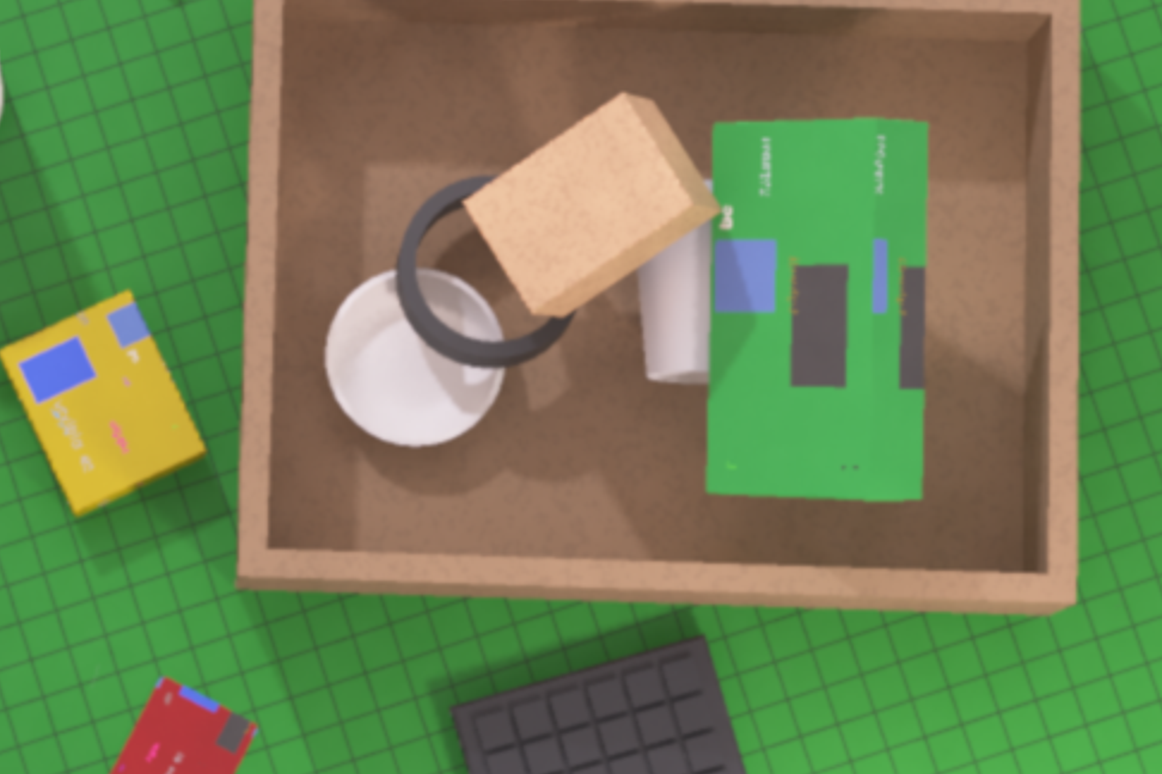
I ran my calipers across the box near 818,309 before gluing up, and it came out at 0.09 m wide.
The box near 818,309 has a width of 0.09 m.
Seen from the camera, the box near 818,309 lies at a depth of 2 m.
